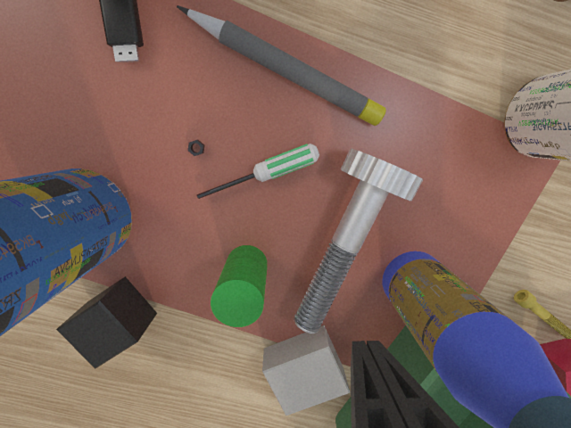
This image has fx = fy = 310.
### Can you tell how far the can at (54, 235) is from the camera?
roughly 14.7 cm

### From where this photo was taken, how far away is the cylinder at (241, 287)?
roughly 17.8 cm

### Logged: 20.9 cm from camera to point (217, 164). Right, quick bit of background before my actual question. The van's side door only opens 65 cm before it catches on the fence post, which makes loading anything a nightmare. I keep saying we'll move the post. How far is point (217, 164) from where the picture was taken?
20.9 cm

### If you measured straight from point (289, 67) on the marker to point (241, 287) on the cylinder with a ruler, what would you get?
roughly 12.9 cm

